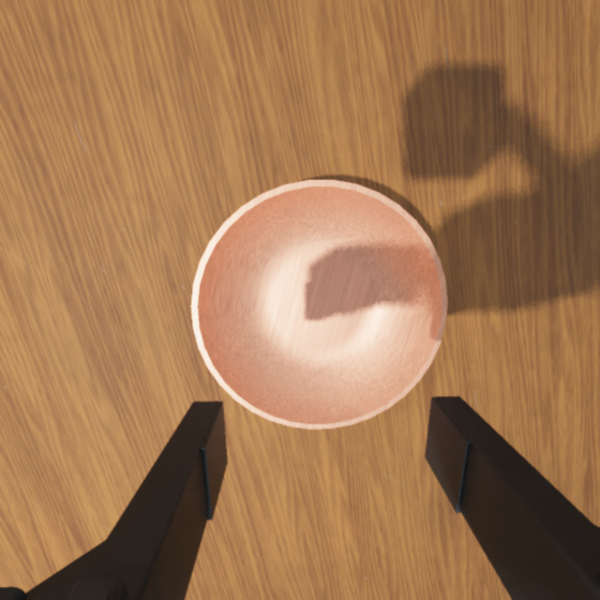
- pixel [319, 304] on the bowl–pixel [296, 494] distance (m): 0.142
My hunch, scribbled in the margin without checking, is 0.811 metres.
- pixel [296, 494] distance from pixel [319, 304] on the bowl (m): 0.142
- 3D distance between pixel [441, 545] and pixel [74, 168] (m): 0.358
